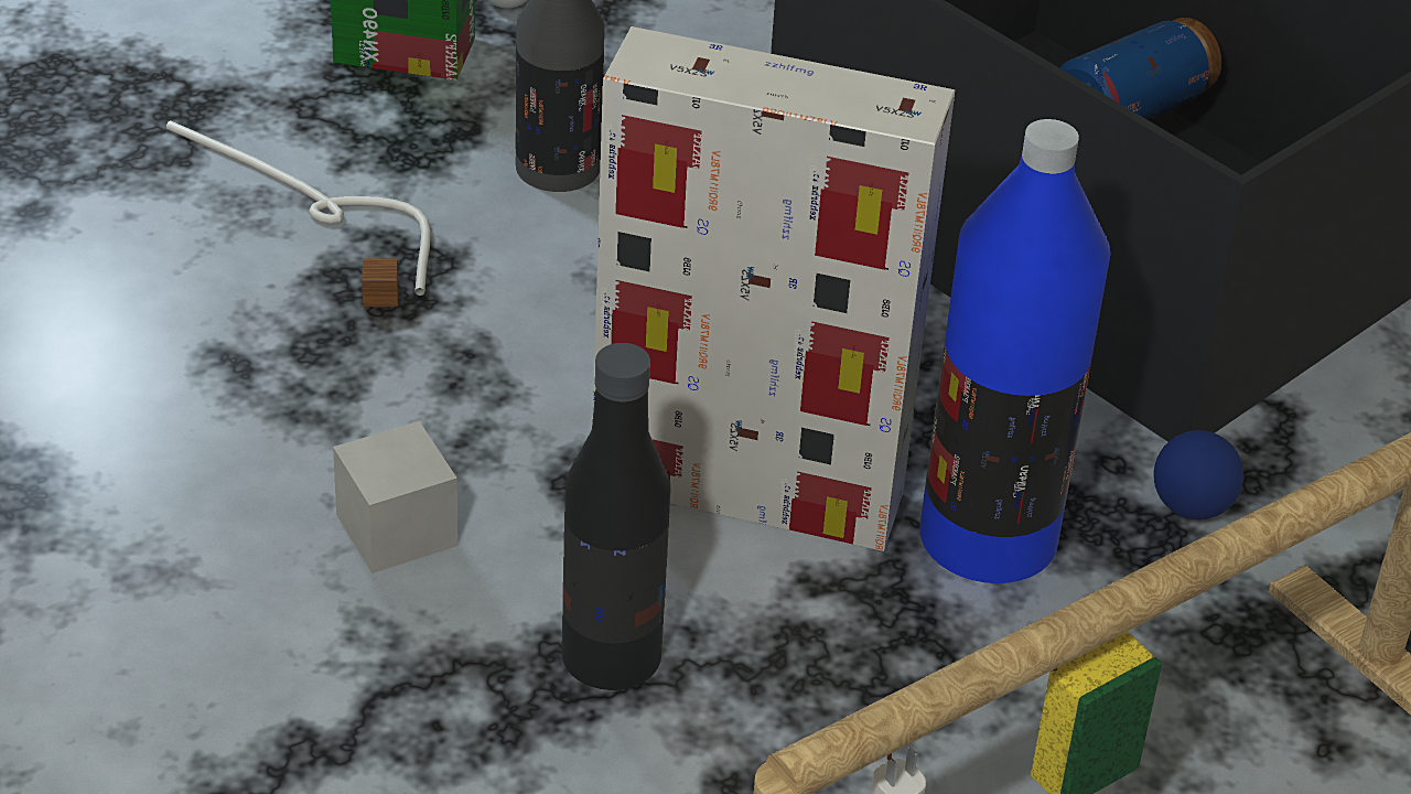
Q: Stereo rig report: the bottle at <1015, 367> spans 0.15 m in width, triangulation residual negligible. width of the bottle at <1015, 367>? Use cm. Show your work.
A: Actual size = 15.0 cm (your figure)
Answer: 15.0 cm
